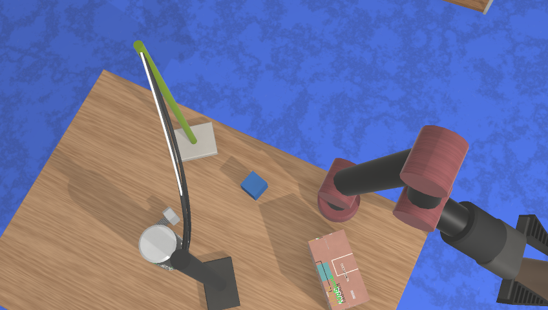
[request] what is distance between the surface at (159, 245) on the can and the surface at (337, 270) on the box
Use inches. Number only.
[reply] 12
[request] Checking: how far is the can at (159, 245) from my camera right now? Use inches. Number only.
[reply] 41
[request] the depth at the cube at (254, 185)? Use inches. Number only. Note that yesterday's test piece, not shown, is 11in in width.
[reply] 45
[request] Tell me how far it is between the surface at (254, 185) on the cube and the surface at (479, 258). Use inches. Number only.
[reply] 17
